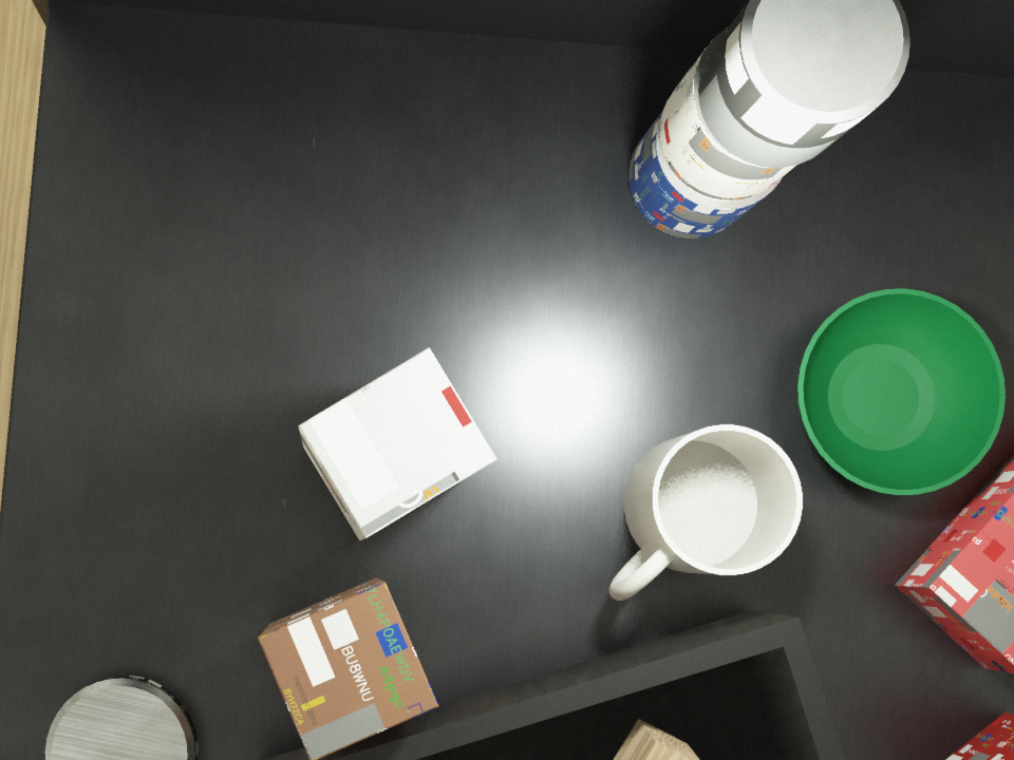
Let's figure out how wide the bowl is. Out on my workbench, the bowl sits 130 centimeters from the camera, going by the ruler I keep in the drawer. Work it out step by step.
Depth = 130.0 cm (given)
Endpoints: (810, 343), (993, 441)
Size in the image = sqrt((993 - 810)**2 + (441 - 343)**2) = 208 px
Focal length ~ 2020 px
Real size = depth * size in the image / focal length = 130.0 * 208 / 2020 = 13.4 cm
